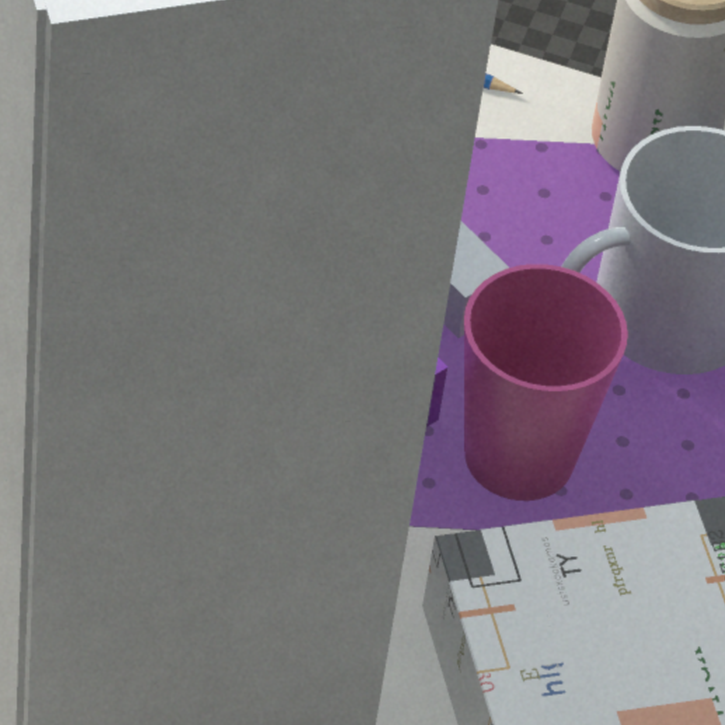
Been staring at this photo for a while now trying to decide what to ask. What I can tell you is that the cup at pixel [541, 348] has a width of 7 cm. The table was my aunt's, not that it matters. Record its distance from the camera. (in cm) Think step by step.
Real size = 7.0 cm (given)
Edges: (464, 382), (610, 382)
Size in the image = 610 − 464 = 146 px
Focal length ≈ 3570 px
Distance from the camera = focal length × real size ÷ size in the image = 3570 × 7.0 ÷ 146 = 171.2 cm
